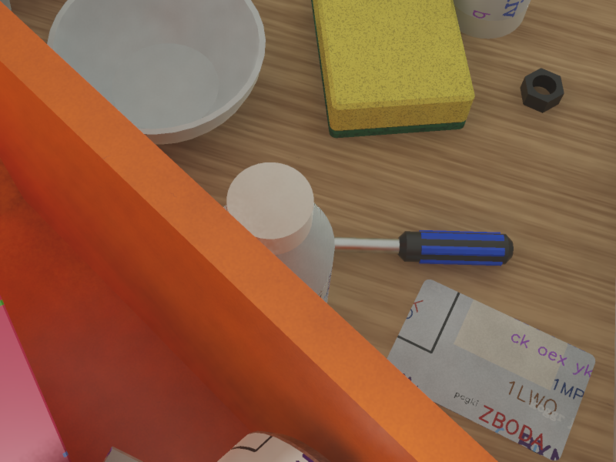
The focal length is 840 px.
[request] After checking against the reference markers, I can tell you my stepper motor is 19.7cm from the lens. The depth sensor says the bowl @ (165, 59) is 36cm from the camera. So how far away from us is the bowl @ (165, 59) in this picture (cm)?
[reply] The answer is 36cm.
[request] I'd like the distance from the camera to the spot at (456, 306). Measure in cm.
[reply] The camera is 31.7cm from the spot at (456, 306).
